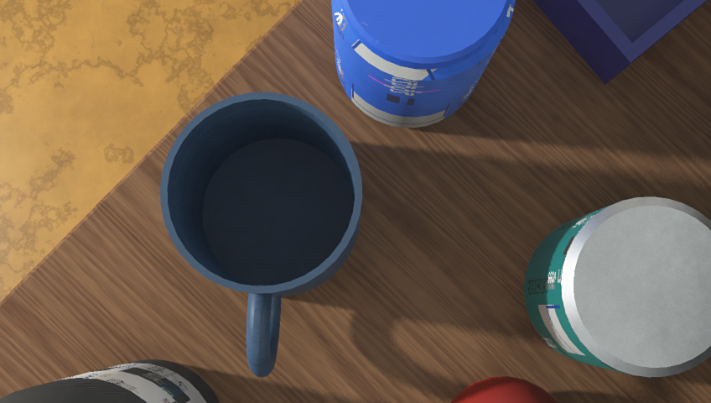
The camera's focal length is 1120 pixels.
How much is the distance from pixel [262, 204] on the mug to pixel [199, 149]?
The distance is about 77 millimeters.
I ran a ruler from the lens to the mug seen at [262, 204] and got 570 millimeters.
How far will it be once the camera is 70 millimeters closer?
It works out to 500 millimeters.
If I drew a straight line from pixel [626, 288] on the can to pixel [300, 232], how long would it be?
Straight line: 177 millimeters.
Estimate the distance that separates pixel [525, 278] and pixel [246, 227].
It comes to 143 millimeters.
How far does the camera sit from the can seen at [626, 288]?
That's 460 millimeters.
